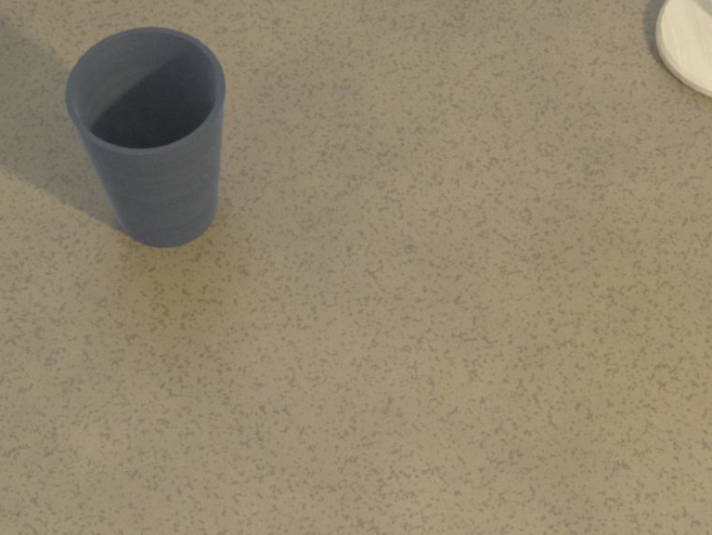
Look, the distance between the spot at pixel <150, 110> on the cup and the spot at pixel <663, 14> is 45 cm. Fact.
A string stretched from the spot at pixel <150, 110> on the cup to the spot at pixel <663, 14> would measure 45 cm.
